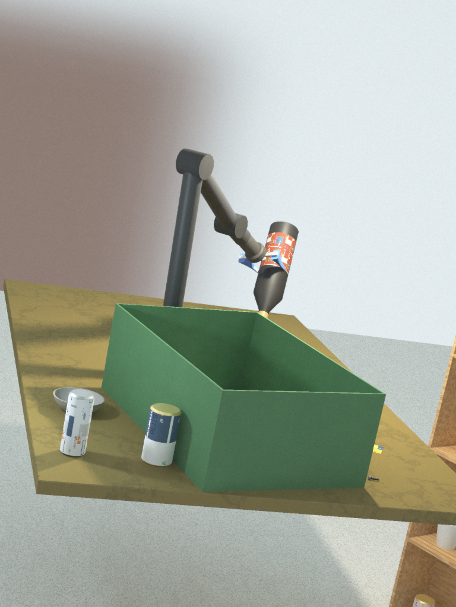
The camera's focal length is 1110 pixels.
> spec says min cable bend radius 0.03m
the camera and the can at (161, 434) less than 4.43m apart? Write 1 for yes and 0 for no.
1
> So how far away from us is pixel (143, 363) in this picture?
2.55m.
